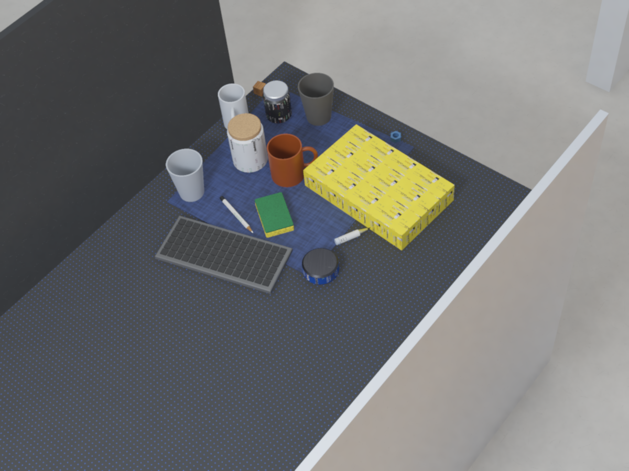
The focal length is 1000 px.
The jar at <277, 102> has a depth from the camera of 2.56 metres.
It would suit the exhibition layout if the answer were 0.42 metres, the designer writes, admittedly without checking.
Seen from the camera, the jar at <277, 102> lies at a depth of 2.56 metres.
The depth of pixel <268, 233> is 2.39 metres.
